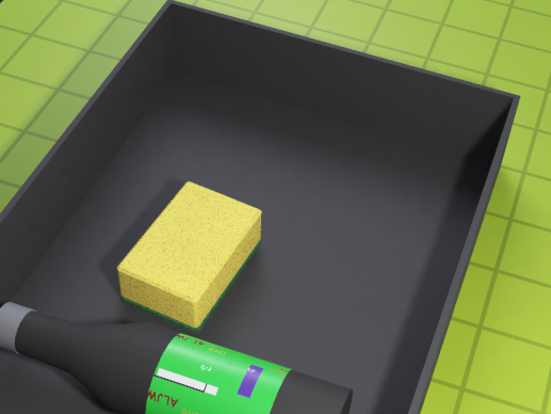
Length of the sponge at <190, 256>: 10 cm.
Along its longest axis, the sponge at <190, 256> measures 10 cm.
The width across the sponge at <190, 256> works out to 6.8 cm.
